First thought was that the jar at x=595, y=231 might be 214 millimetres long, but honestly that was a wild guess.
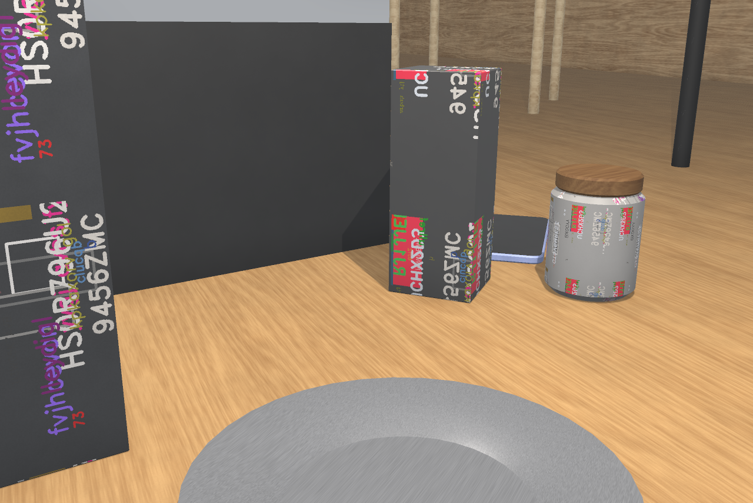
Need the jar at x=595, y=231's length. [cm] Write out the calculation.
Distance ~ 62.2 cm
Edges: (589, 301), (600, 164)
Apparent span = sqrt((600 - 589)**2 + (301 - 164)**2) = 137 px
Focal length ~ 750 px
True span = distance * apparent span / focal length = 62.2 * 137 / 750 = 11.4 cm
